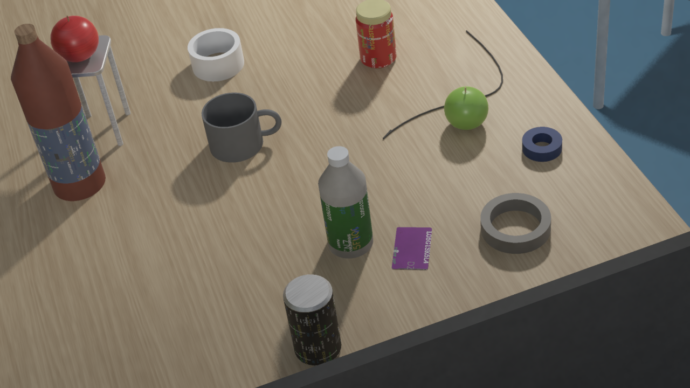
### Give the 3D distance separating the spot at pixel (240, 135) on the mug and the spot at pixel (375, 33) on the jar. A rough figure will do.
31 cm

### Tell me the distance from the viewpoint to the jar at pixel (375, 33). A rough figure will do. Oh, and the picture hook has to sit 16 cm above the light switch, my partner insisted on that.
201 cm

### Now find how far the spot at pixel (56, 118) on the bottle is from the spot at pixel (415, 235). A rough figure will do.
58 cm

